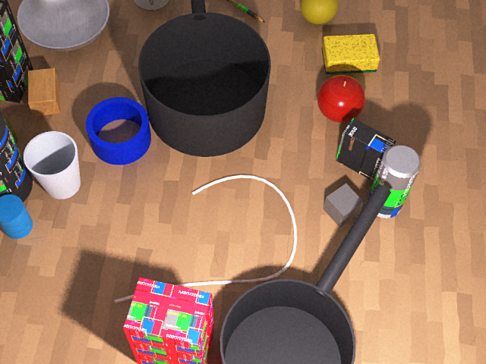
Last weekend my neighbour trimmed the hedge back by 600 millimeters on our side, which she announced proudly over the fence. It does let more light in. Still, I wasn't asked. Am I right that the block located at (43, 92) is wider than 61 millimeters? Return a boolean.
False
